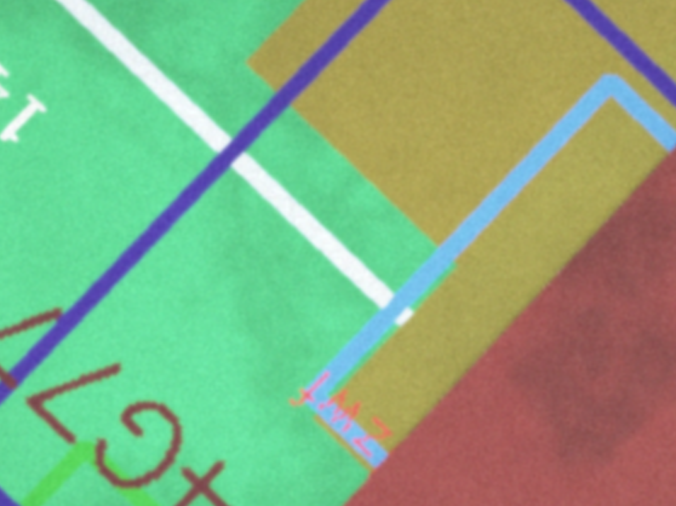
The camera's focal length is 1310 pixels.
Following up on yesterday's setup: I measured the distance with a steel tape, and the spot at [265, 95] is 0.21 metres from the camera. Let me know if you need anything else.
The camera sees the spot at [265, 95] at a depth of 0.21 metres.
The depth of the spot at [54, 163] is 0.21 metres.
